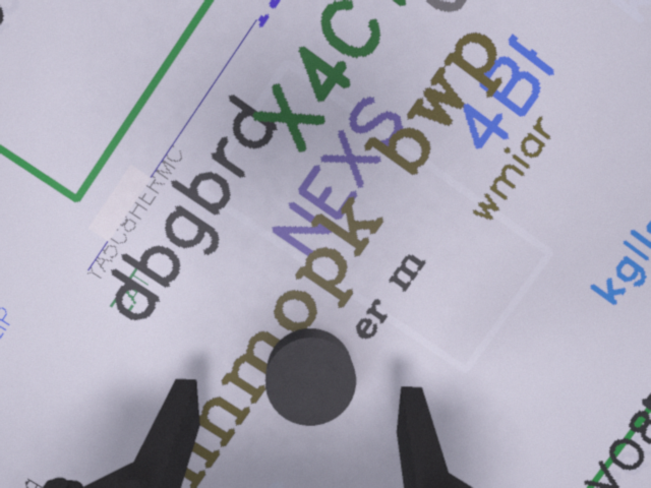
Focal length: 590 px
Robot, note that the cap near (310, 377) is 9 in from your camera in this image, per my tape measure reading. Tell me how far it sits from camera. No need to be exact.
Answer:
9 in
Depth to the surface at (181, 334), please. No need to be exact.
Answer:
~9 in
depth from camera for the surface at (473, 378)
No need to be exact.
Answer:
~10 in
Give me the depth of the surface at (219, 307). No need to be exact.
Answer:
~9 in
